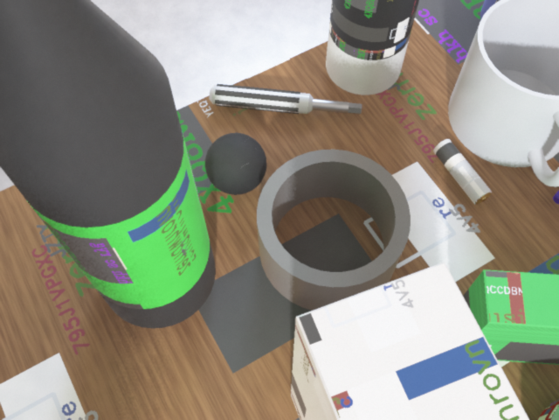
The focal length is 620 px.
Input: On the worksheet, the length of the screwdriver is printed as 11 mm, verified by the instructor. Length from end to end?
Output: About 11.4 cm, going by the photo. Is 11 mm a typo?
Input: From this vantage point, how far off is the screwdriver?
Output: 45.9 cm
